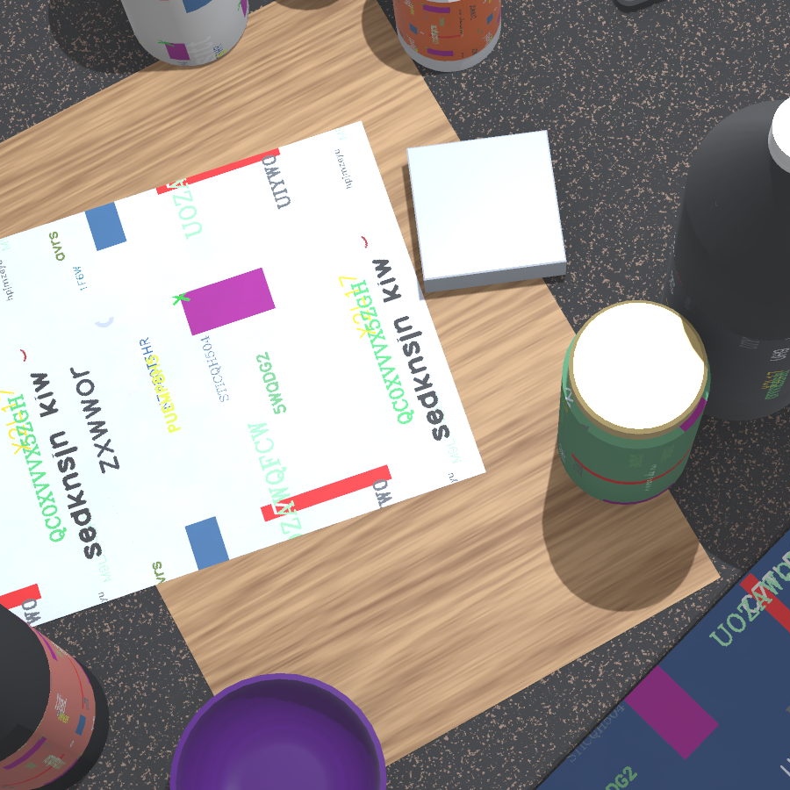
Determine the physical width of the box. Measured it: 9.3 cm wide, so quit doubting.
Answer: The width across the box works out to 9.3 cm.
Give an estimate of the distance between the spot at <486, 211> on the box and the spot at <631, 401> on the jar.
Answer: Between the spot at <486, 211> on the box and the spot at <631, 401> on the jar, the distance is 24.8 cm.
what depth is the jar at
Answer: The range from the camera to the jar is 127.9 cm.
